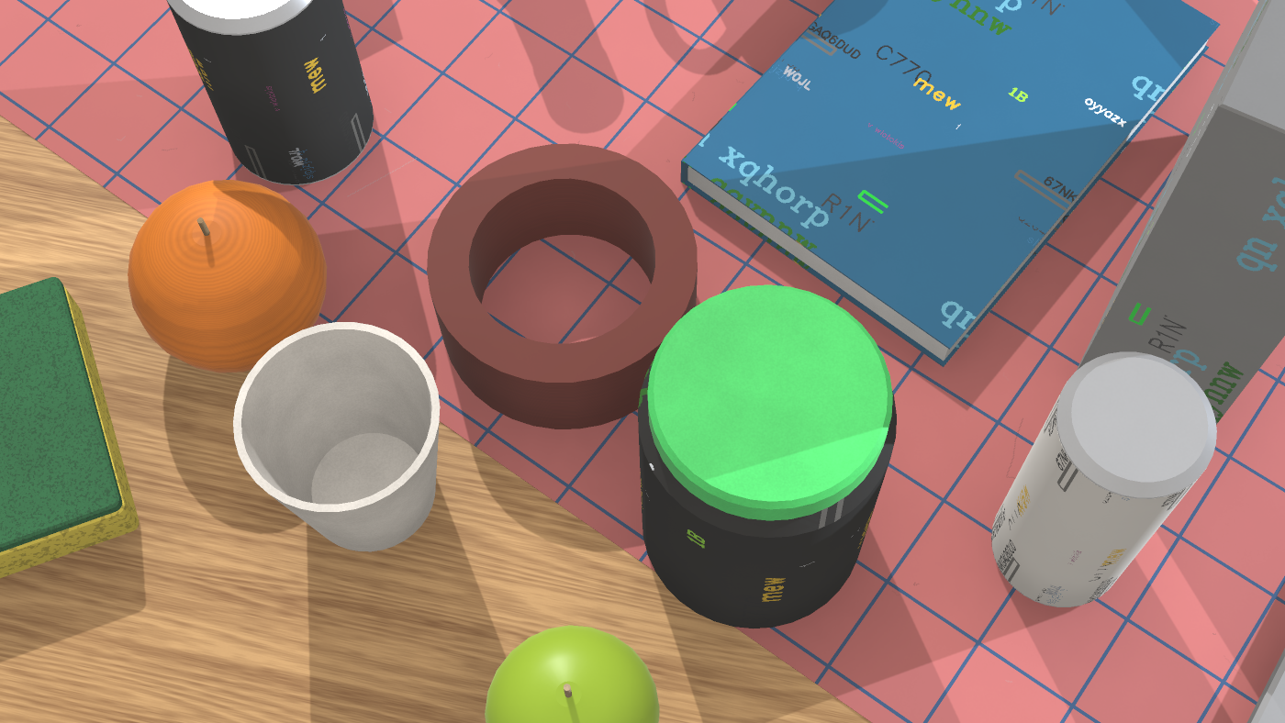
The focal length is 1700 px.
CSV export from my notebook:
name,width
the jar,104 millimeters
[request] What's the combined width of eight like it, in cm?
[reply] 83.2
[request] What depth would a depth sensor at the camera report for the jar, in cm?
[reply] 68.2
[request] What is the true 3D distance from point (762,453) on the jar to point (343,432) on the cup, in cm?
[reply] 26.6
